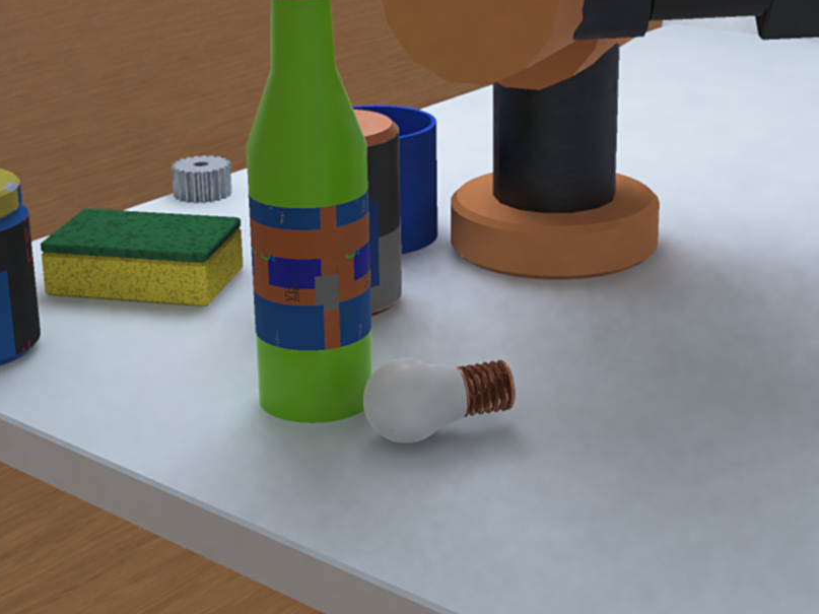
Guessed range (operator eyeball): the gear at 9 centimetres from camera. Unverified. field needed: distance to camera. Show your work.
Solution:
True size ~ 4.2 cm
Edges: (172, 181), (230, 177)
Apparent size = sqrt((230 - 172)**2 + (181 - 177)**2) = 58 px
Focal length ~ 1650 px
Distance from the camera = focal length * true size / apparent size = 1650 * 4.2 / 58 = 119.5 cm
